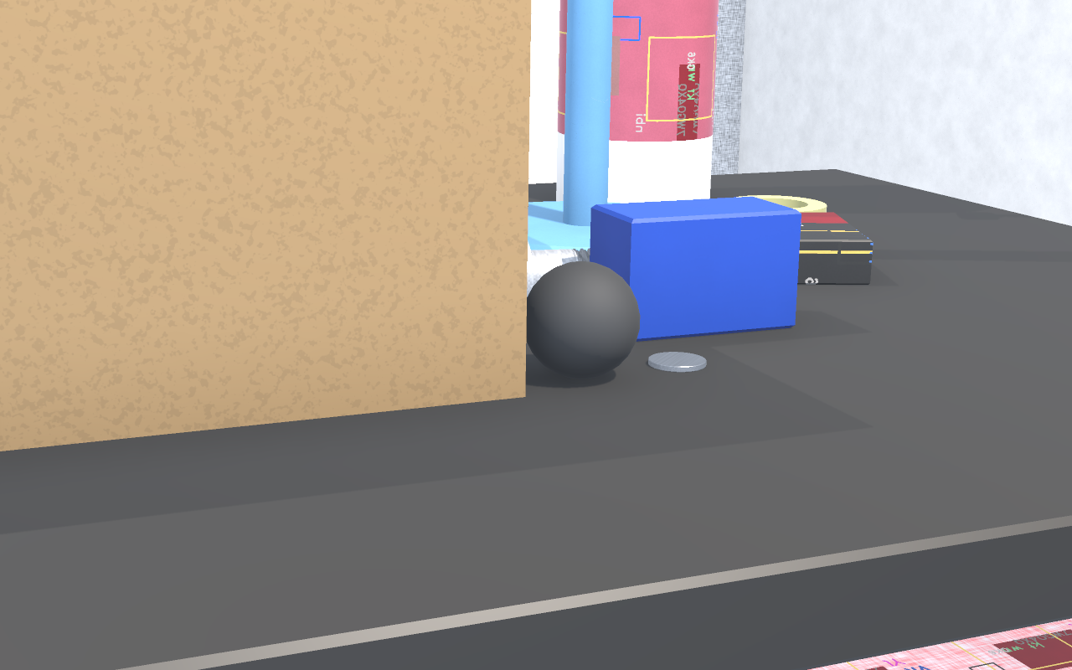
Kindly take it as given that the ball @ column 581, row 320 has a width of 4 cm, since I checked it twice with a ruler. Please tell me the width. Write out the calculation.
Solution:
Real size = 4.0 cm (your figure)
There's nothing to calculate: the width is 4.0 cm.
